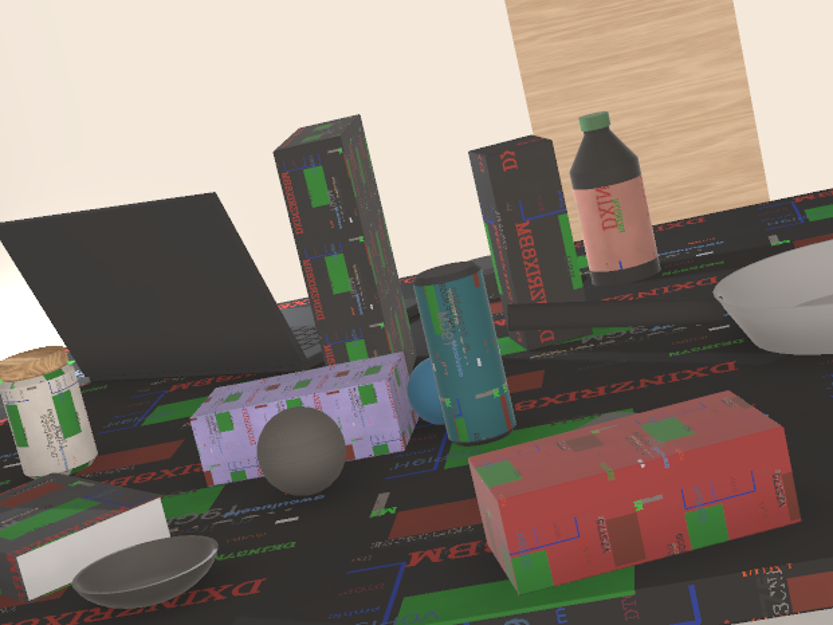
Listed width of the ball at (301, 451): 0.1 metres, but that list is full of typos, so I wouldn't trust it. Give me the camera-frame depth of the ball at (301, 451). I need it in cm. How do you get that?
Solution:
Real span ≈ 6.4 cm
Opposite edges: (258, 451), (345, 451)
Span in pixels = 345 - 258 = 87 px
Focal length ≈ 1850 px
Depth = focal length * real span / span in pixels = 1850 * 6.4 / 87 = 136.1 cm
